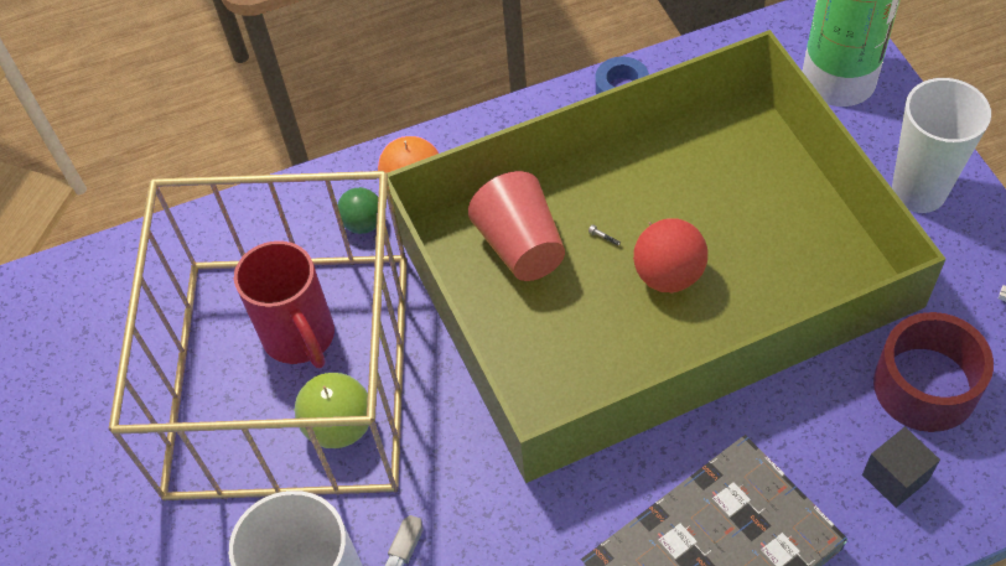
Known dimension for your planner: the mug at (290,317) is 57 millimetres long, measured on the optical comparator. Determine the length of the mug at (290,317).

57 millimetres

